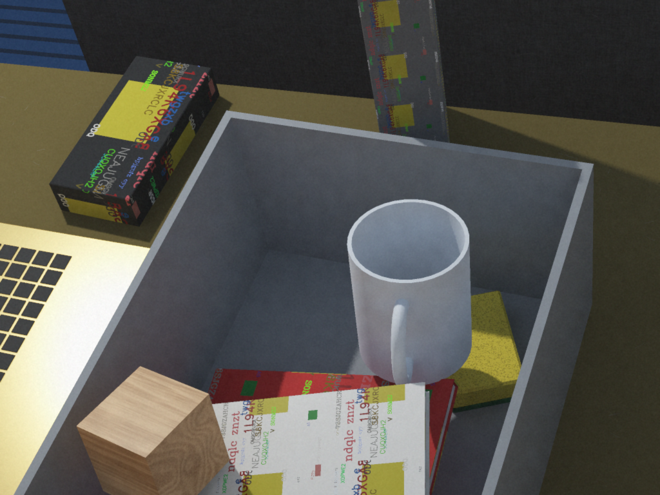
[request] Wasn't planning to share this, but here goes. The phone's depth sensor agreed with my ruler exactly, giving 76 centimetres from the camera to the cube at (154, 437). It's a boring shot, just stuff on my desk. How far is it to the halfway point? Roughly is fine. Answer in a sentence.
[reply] That comes to 38 centimetres.
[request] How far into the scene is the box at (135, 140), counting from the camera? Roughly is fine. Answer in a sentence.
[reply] The camera is 115 centimetres from the box at (135, 140).
